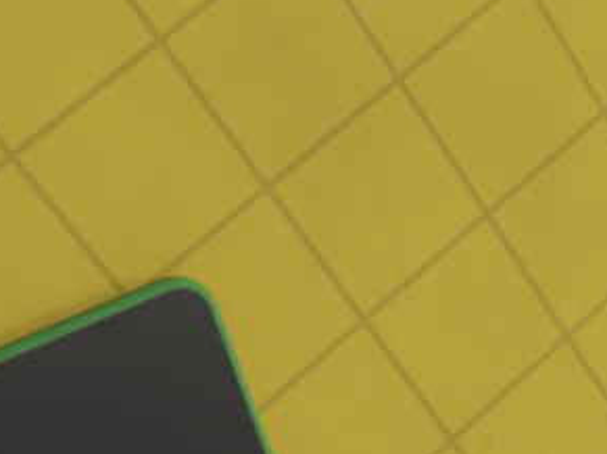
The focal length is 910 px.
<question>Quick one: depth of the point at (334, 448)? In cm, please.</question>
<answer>24.7cm</answer>
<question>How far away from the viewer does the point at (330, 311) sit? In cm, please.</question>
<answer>24.2cm</answer>
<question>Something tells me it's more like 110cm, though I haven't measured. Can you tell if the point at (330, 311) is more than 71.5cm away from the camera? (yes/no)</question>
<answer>no</answer>
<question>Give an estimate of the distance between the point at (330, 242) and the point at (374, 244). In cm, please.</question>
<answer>1.3cm</answer>
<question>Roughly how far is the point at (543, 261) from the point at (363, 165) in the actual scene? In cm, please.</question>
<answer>6.2cm</answer>
